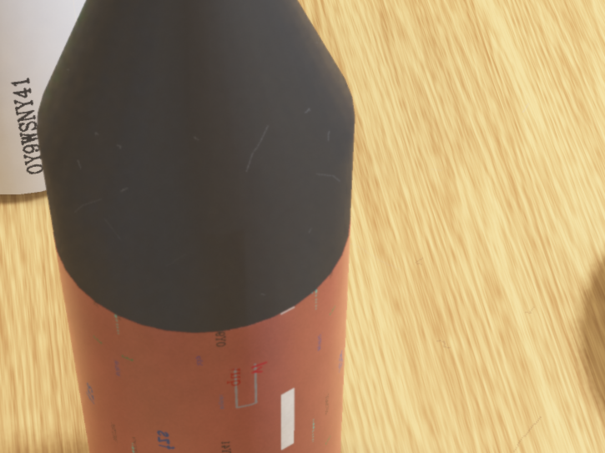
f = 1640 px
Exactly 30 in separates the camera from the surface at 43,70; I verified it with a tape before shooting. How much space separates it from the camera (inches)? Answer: The camera is 30 in from the surface at 43,70.
